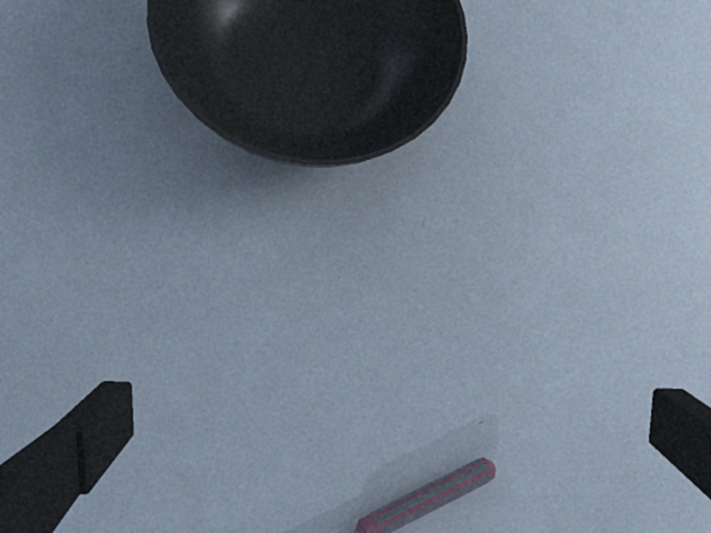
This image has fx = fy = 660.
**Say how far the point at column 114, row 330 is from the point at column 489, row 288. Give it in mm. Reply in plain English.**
Around 207mm.

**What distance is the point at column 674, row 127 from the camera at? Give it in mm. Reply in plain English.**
It's about 439mm away.

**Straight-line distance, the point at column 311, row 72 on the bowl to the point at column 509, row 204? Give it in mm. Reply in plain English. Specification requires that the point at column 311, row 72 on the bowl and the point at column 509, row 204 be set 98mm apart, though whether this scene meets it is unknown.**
approx 144mm

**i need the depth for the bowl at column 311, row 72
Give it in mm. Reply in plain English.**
398mm or so.

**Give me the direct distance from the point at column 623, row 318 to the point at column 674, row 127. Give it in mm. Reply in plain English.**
I'd say 141mm.

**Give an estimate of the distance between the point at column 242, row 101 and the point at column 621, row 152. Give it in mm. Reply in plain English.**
Close to 241mm.

